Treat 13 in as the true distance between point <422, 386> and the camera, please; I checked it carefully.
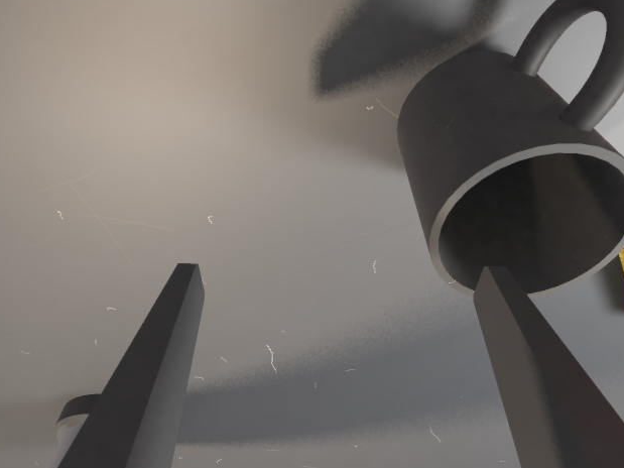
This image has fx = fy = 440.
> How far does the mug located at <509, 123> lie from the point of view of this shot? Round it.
5 in from the camera.
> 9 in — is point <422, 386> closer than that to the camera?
No
